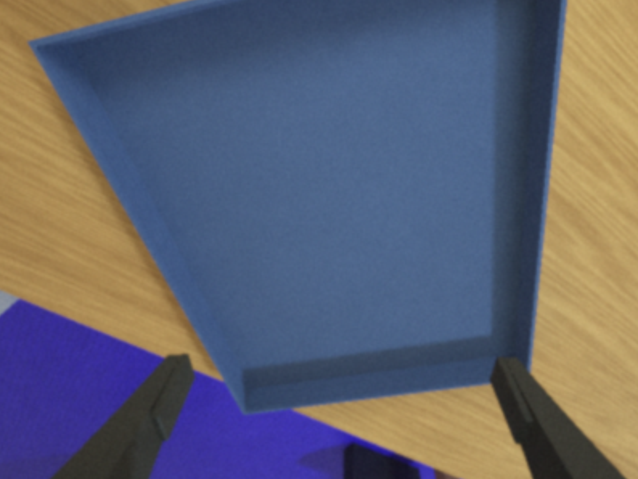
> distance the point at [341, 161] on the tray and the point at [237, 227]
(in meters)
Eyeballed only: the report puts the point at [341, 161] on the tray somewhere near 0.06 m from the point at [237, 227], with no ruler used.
Straight line: 0.08 m.
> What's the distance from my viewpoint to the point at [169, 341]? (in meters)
The camera is 0.29 m from the point at [169, 341].
